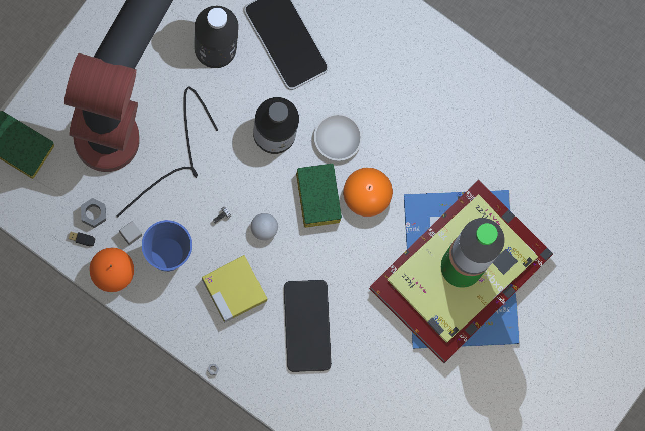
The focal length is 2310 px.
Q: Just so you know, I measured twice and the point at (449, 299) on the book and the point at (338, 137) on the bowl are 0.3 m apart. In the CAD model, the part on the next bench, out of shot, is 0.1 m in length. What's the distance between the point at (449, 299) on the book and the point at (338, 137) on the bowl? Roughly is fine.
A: 0.3 m
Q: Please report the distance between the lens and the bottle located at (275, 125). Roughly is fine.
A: 3.3 m
